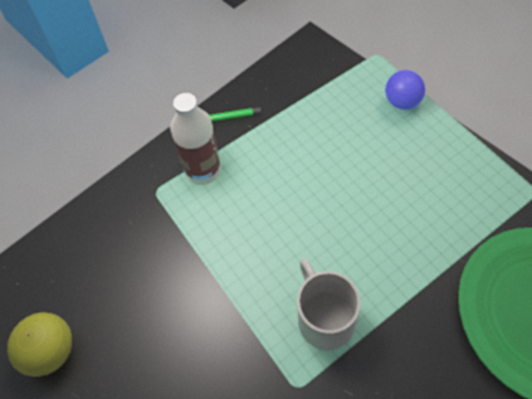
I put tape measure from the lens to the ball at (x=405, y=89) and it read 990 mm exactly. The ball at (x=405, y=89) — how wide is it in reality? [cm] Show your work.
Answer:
Depth ≈ 99.0 cm (from the question)
Endpoints: (385, 89), (424, 89)
Apparent span = 424 - 385 = 39 px
Focal length ≈ 600 px
Physical span = depth * apparent span / focal length = 99.0 * 39 / 600 = 6.4 cm
